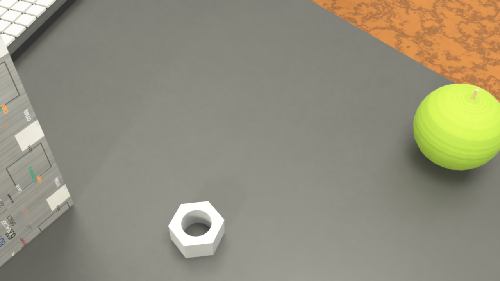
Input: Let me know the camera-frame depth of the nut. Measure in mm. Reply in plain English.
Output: In camera coordinates, the nut has a depth of 435 mm.
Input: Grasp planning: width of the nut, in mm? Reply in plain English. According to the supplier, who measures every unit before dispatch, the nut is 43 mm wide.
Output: Edge to edge, the nut spans 43 mm.
